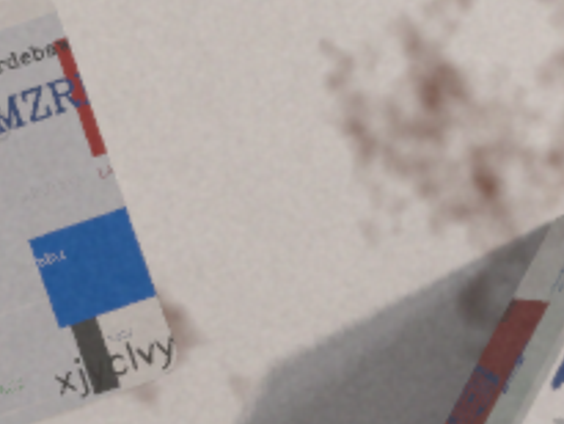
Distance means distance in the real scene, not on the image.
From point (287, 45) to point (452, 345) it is 4.6 centimeters.
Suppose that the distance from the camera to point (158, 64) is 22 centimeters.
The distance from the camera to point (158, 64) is 22 centimeters.
